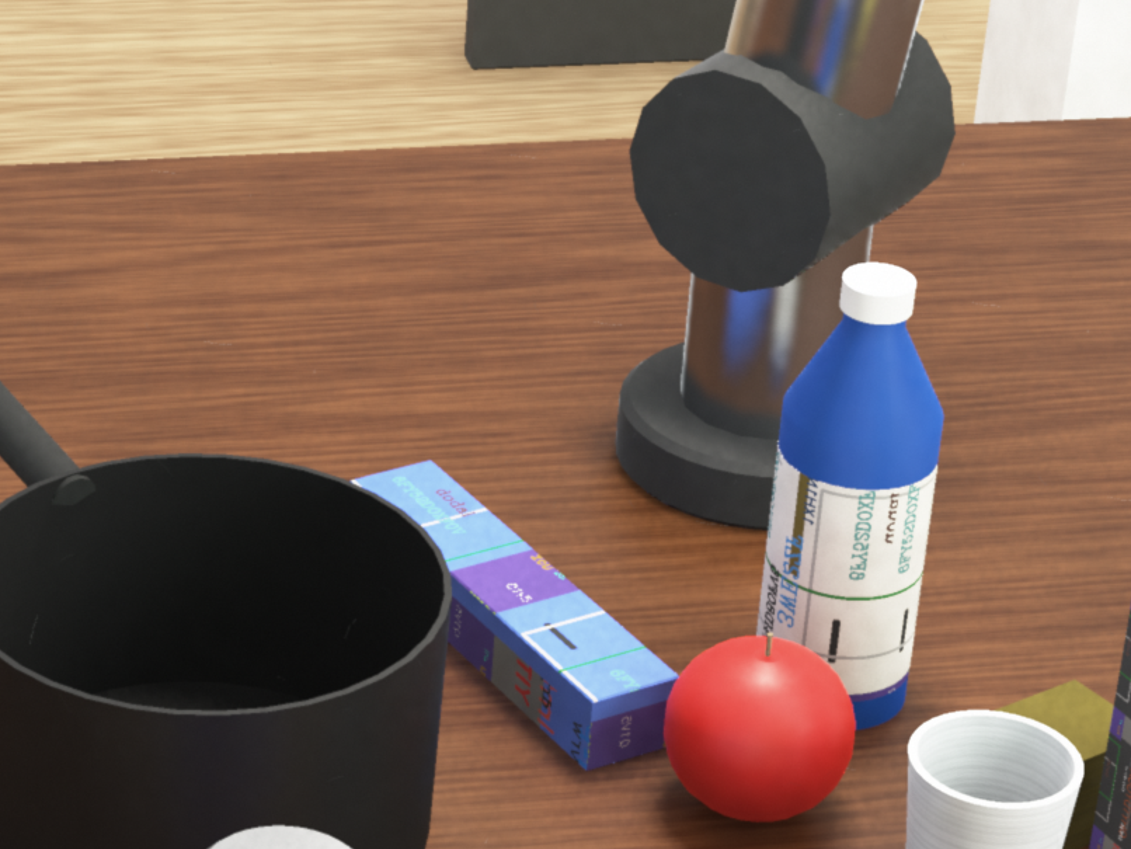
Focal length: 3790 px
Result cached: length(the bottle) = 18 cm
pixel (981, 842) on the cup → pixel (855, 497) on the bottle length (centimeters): 21
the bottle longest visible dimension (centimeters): 18
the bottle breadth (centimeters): 7
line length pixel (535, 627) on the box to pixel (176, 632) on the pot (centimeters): 16
